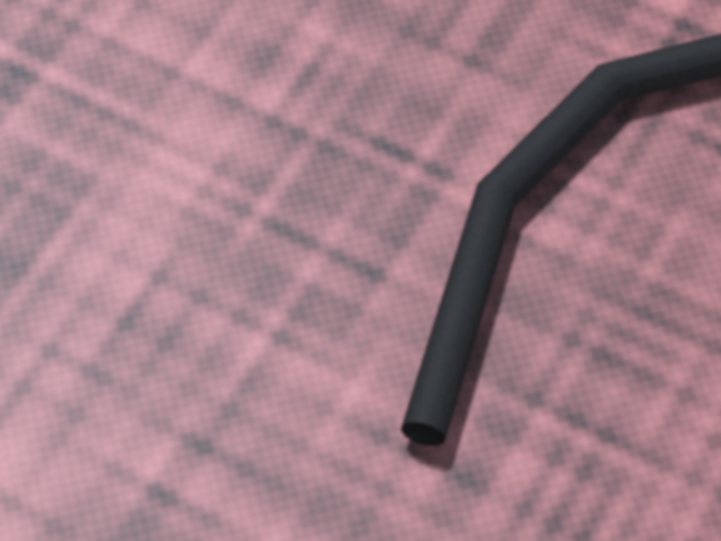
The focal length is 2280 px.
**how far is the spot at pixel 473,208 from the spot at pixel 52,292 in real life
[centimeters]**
5.9 cm

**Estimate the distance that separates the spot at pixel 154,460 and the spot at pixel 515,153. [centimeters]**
6.7 cm

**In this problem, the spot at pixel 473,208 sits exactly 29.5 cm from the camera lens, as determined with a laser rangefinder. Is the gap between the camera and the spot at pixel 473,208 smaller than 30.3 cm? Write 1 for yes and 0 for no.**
1

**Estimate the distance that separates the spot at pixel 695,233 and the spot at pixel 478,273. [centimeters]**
3.1 cm

